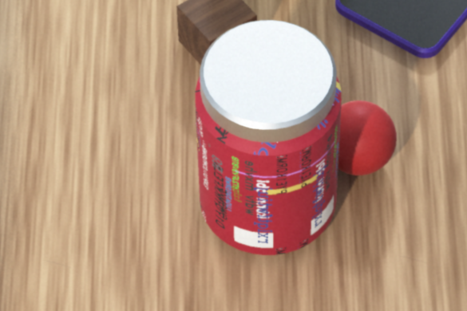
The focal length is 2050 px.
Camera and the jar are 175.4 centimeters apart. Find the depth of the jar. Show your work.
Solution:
Depth ≈ 175.4 cm, as given
So the depth is 175.4 cm.
